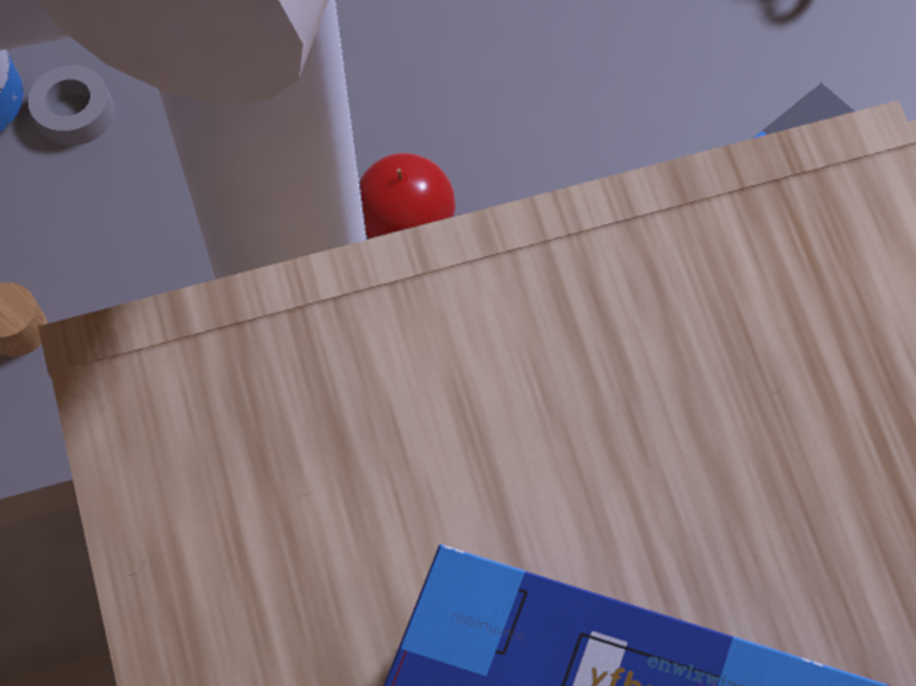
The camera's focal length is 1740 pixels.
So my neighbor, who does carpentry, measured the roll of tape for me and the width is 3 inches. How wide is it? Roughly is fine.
3 inches
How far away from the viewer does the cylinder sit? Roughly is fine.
63 inches
